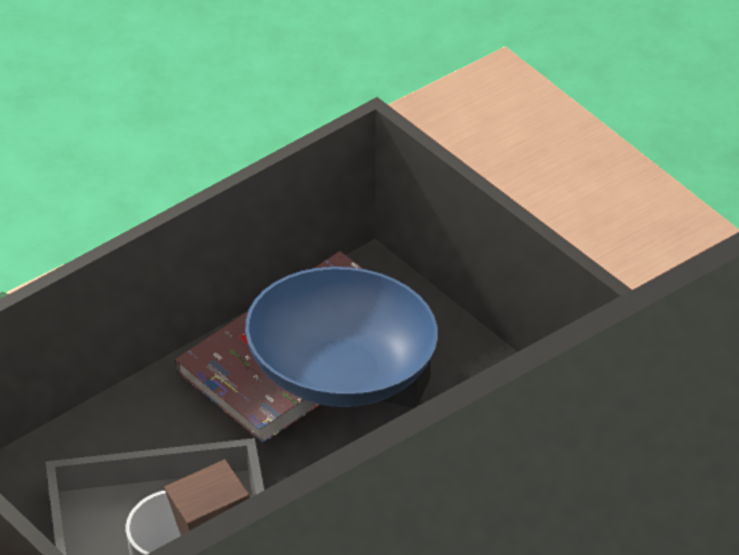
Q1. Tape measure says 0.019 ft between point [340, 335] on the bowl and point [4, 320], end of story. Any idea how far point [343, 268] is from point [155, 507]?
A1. The distance is about 1.1 ft.

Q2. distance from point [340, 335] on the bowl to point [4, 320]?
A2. Roughly 1.1 ft. The 0.019 ft figure must have the wrong number or unit.

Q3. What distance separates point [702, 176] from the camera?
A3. Somewhere near 14.7 ft.

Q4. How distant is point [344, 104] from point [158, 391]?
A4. Close to 4.8 ft.

